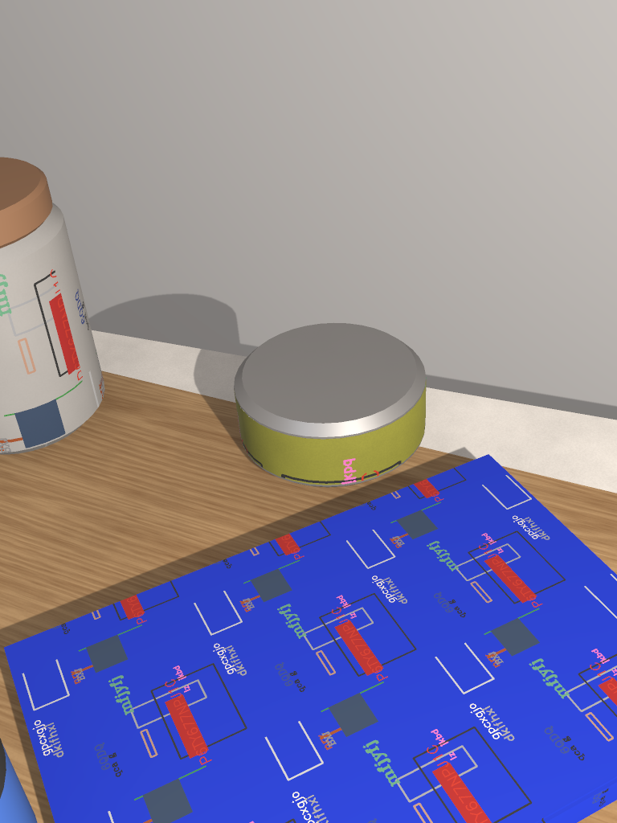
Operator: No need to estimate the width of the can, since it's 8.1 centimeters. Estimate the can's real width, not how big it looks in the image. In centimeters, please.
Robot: 8.1
